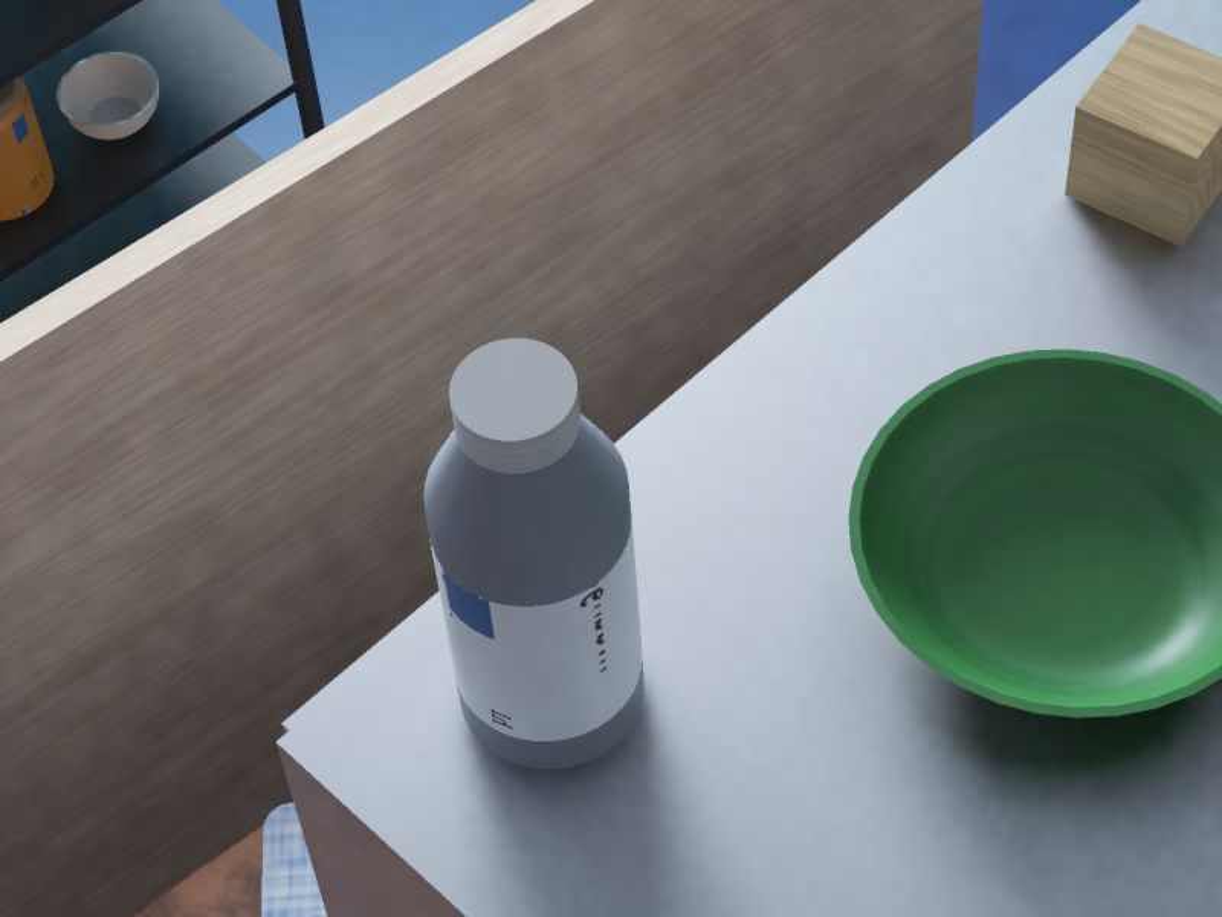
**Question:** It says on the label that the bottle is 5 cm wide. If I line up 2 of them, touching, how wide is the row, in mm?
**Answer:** 100 millimeters

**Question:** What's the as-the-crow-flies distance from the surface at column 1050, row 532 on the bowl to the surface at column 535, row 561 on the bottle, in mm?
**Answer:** ~181 millimeters

